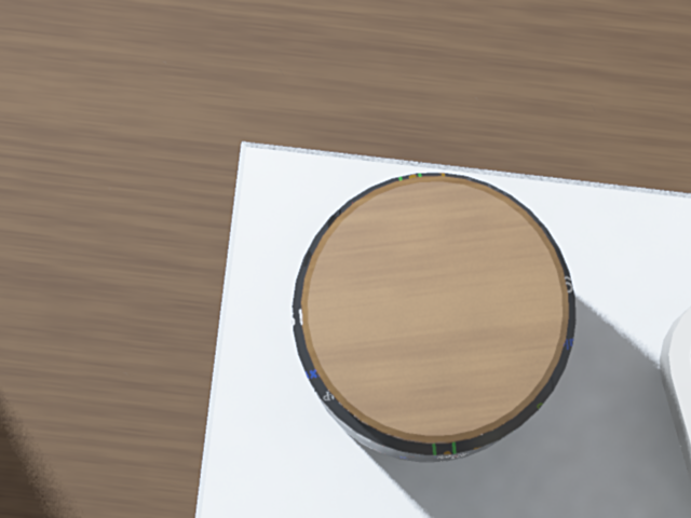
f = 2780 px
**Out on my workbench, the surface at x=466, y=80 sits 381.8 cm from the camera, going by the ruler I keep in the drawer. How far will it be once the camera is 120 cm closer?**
That would be 261.8 cm.

